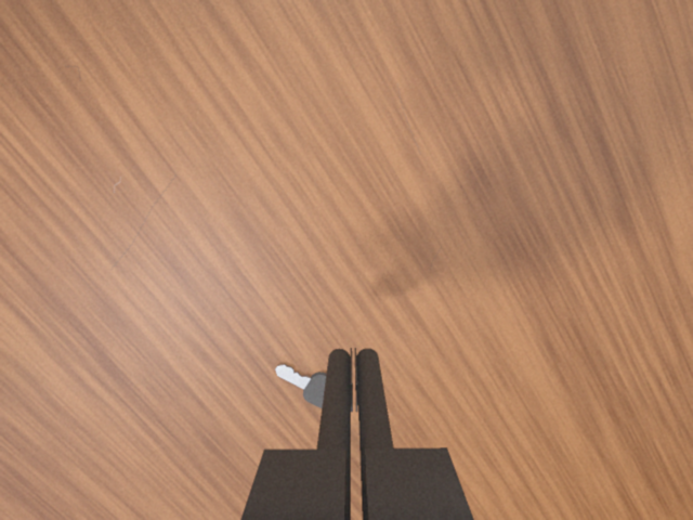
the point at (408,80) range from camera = 16.6 cm.
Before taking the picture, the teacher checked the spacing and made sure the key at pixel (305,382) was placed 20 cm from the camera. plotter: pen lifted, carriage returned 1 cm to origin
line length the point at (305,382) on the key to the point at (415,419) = 8 cm.
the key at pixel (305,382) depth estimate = 20 cm.
